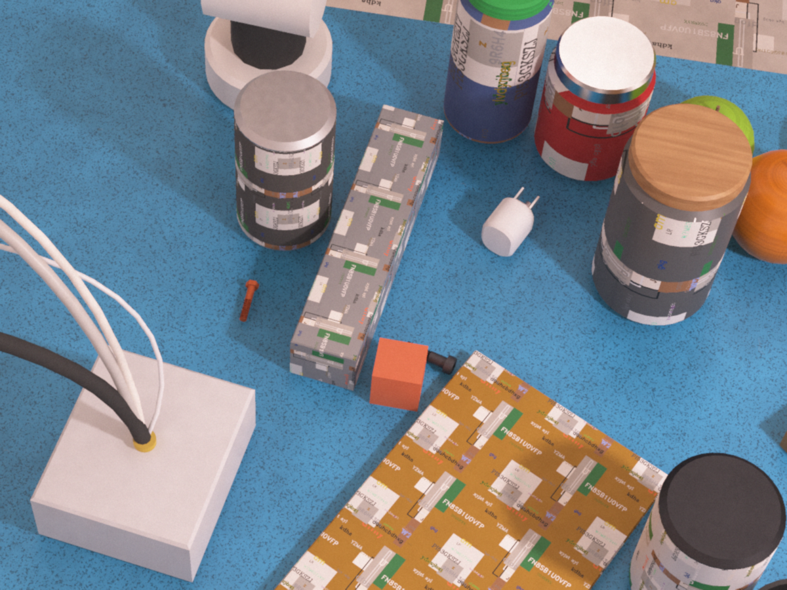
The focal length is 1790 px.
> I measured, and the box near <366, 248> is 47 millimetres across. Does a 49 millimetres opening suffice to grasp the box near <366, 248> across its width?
yes
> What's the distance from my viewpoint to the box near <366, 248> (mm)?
1140 millimetres
